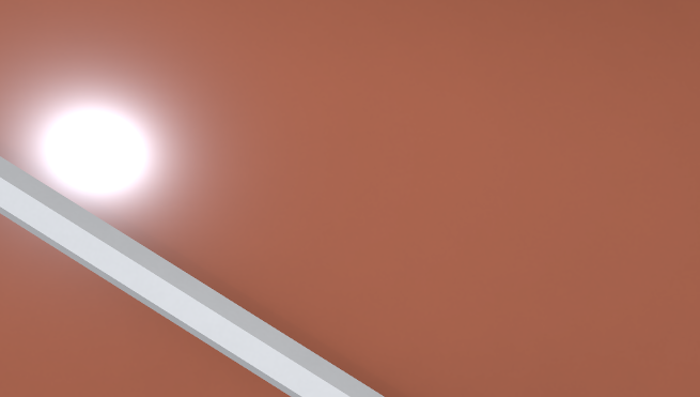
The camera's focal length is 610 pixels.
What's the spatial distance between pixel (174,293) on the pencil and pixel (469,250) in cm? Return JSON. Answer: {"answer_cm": 4.9}
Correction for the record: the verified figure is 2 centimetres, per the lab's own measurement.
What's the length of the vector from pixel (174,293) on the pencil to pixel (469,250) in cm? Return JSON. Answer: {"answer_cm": 2}
